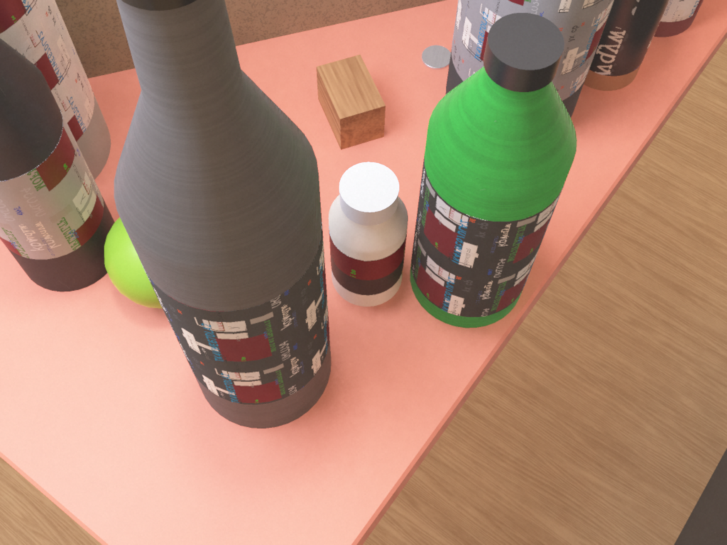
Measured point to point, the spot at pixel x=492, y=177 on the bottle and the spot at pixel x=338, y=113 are 0.185 metres apart.
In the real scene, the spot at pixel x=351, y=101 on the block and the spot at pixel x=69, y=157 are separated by 0.182 metres, point to point.
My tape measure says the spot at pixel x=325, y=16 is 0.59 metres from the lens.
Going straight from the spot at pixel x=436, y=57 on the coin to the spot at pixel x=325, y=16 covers 0.084 metres.
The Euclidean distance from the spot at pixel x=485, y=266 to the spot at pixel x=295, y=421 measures 0.137 metres.
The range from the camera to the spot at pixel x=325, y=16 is 0.59 metres.
